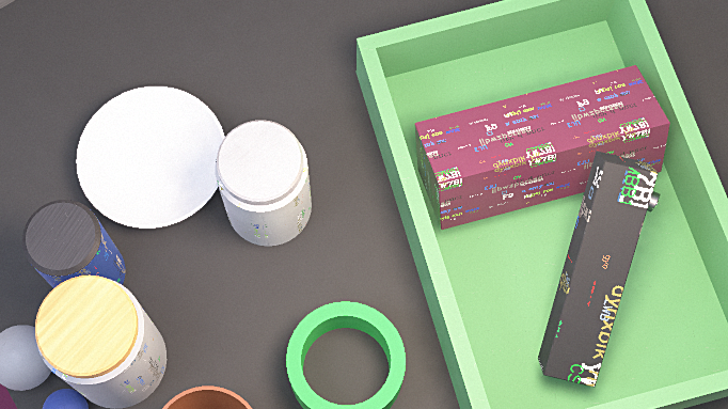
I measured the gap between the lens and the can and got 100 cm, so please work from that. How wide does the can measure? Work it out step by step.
Distance from the camera ≈ 100.0 cm (from the question)
Edge pixels: (22, 245), (112, 241)
Apparent size = √((112 − 22)² + (245 − 241)²) = 90 px
Focal length ≈ 1200 px
True size = distance from the camera × apparent size ÷ focal length = 100.0 × 90 ÷ 1200 = 7.5 cm
